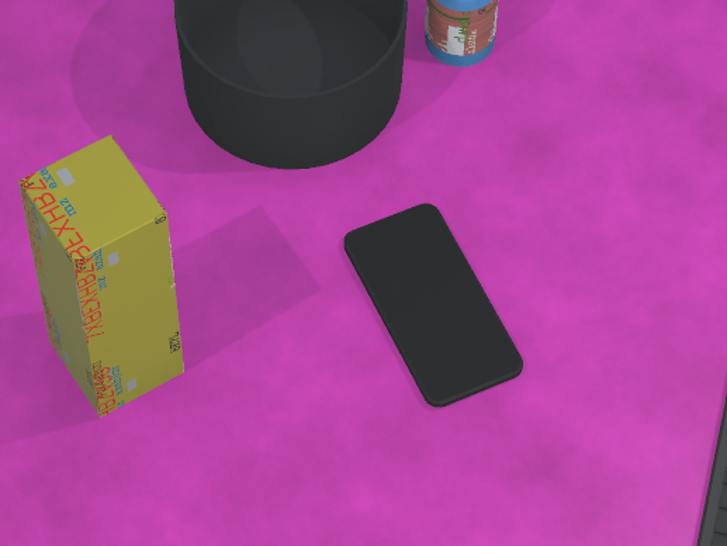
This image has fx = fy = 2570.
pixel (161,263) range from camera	5.5 feet.
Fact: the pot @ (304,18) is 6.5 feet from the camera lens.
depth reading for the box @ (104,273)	5.4 feet.
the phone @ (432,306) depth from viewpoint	6 feet.
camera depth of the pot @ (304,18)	6.5 feet.
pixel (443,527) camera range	5.8 feet.
